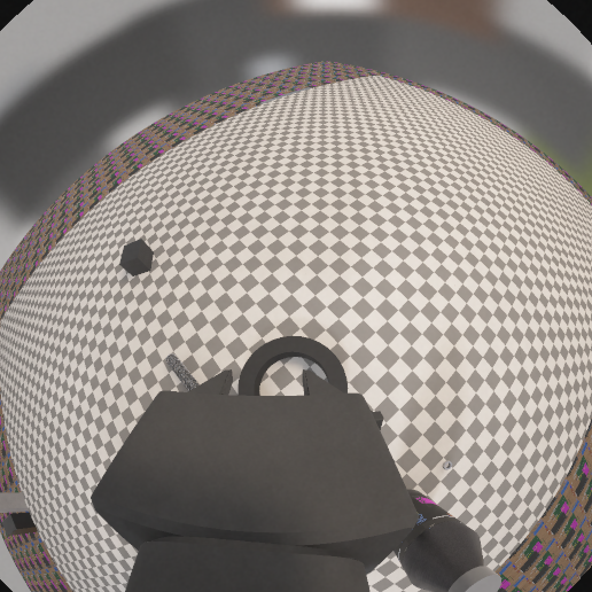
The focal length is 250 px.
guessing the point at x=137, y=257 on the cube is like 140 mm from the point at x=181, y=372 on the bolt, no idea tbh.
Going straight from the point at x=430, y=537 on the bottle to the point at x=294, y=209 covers 414 mm.
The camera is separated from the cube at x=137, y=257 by 315 mm.
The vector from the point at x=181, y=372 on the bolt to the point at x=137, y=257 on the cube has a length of 191 mm.
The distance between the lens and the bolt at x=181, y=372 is 253 mm.
